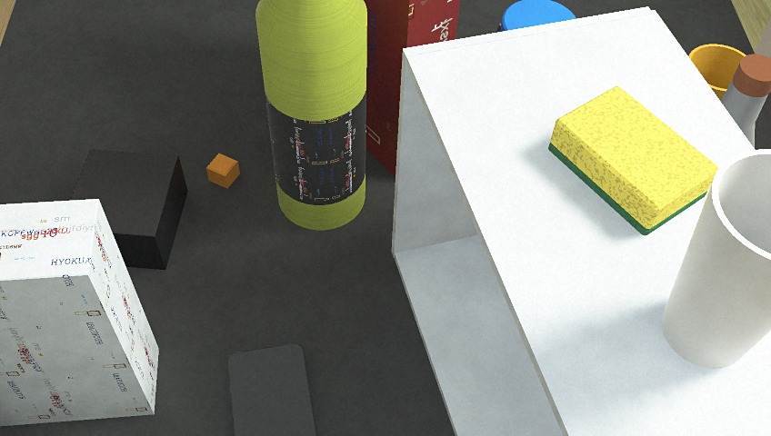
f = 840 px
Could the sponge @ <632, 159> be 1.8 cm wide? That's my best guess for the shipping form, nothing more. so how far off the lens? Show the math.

Physical span ≈ 6.2 cm
Edge pixels: (597, 194), (663, 121)
Span in pixels = √((663 - 597)² + (194 - 121)²) = 98 px
Depth = focal length × physical span / span in pixels = 840 × 6.2 / 98 = 53.1 cm
